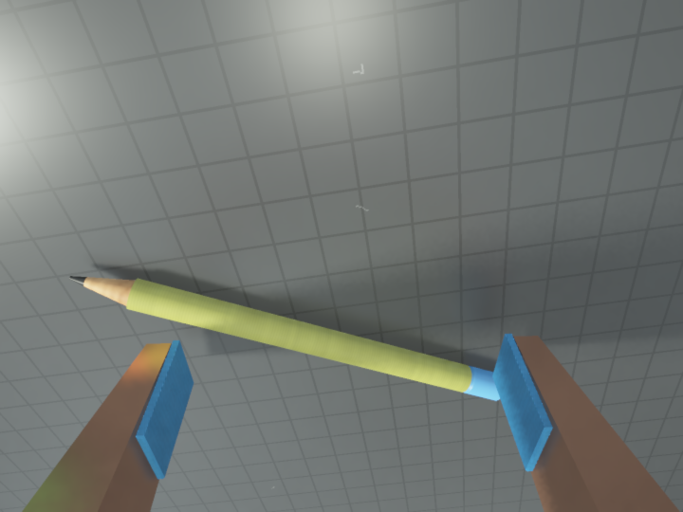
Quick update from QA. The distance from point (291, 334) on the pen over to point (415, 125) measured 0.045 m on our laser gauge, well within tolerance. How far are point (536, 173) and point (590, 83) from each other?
~0.015 m
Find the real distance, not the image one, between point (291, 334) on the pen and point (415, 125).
0.045 m
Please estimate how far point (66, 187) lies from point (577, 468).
~0.09 m
